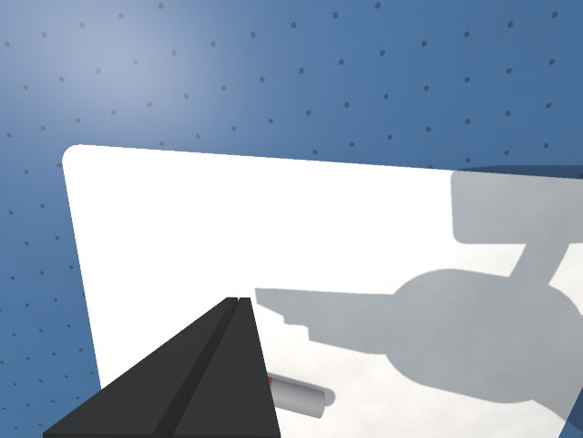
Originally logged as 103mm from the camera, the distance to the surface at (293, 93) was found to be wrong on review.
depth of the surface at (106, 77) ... 129mm
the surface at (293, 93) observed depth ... 130mm
